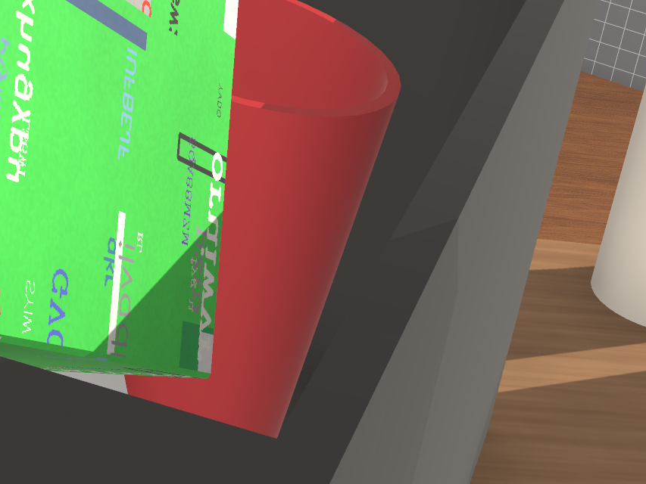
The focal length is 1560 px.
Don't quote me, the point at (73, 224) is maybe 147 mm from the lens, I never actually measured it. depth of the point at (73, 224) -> Maybe 196 mm.
